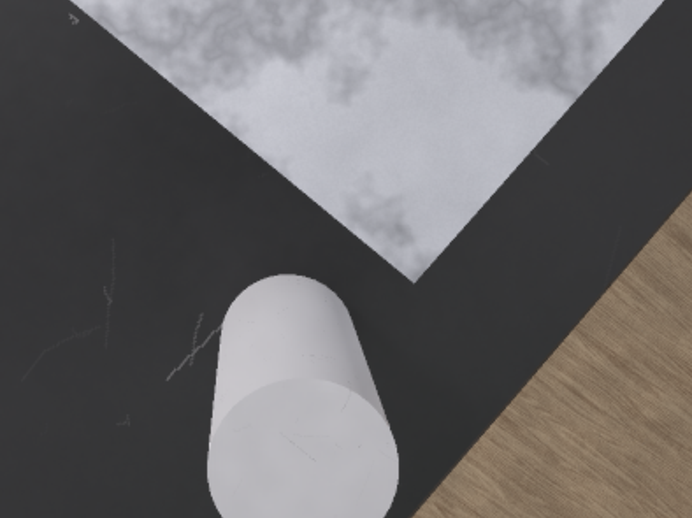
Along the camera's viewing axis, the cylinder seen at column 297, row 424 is 20 cm out.
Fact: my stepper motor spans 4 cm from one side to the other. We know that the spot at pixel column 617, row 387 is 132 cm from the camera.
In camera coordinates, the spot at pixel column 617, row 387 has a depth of 132 cm.
